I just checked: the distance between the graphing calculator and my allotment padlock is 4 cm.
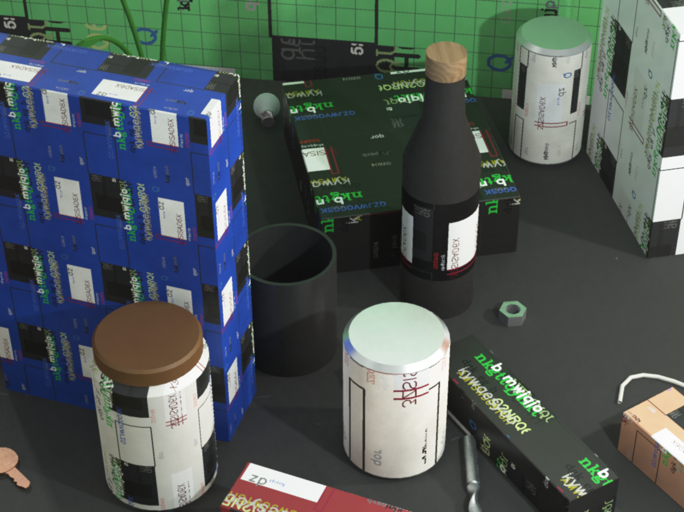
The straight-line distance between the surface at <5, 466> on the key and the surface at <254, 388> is 19 cm.
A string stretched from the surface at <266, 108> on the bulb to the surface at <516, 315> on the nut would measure 35 cm.
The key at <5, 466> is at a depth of 114 cm.
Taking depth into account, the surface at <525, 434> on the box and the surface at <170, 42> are 63 cm apart.
